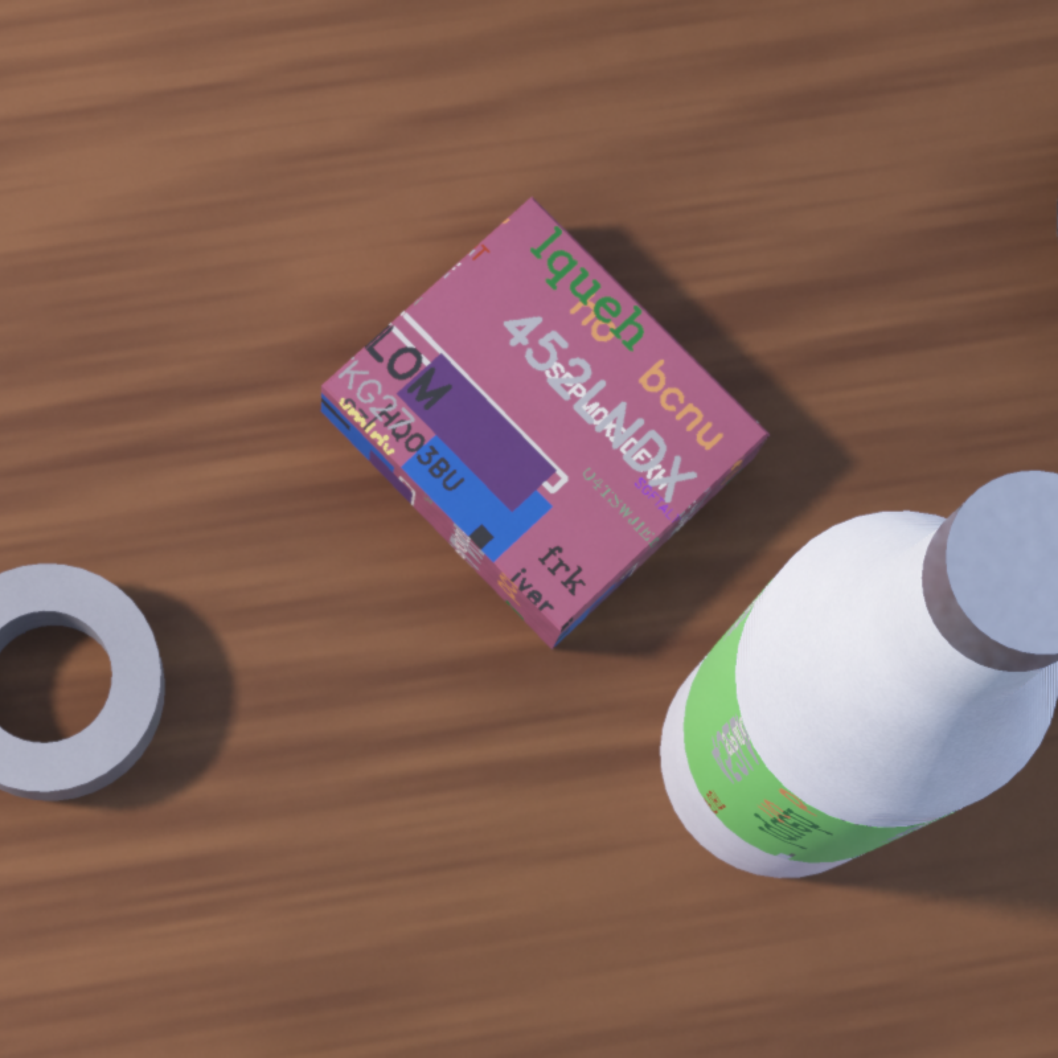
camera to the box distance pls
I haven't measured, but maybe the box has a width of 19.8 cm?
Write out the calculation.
Actual span ≈ 8.5 cm
Opposite edges: (421, 295), (662, 543)
Apparent span = √((662 − 421)² + (543 − 295)²) = 346 px
Focal length ≈ 2580 px
Distance from the camera = focal length × actual span ÷ apparent span = 2580 × 8.5 ÷ 346 = 63.4 cm
